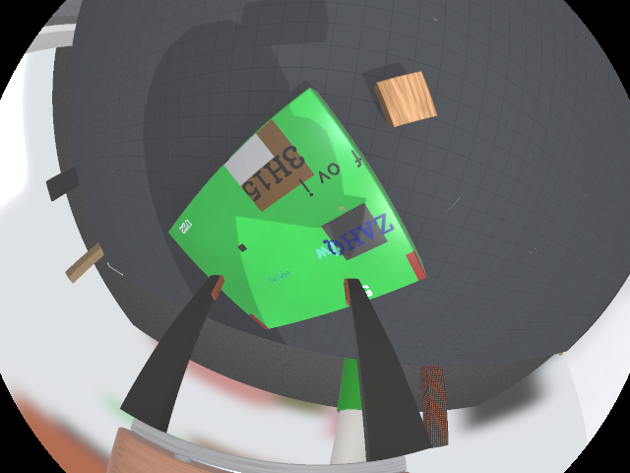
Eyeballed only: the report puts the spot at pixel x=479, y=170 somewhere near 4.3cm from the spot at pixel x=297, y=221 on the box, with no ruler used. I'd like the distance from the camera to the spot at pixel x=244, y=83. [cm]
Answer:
around 10.3cm
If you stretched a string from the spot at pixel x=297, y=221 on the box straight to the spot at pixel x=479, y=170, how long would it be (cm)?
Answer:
around 12.1cm
